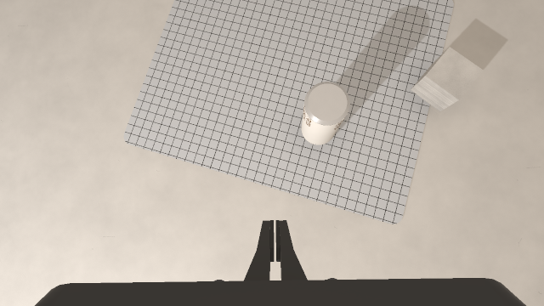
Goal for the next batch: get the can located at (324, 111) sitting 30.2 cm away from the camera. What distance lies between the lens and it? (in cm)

approximately 35.4 cm

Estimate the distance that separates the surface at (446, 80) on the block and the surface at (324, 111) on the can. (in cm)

approximately 20.6 cm

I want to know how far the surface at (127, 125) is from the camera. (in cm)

approximately 51.3 cm

